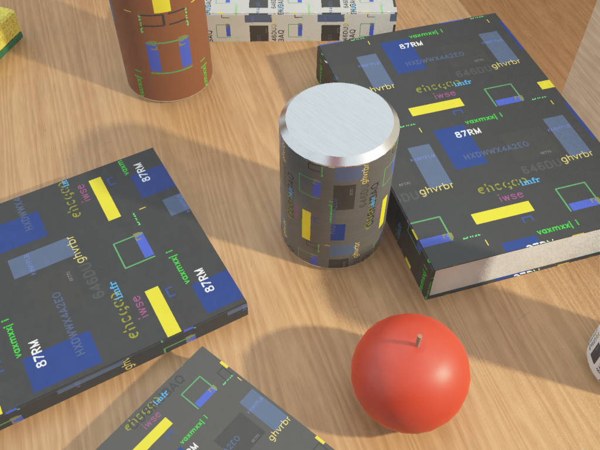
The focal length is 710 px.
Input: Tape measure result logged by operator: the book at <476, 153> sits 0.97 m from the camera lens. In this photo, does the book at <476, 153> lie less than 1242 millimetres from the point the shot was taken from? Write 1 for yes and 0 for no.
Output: 1
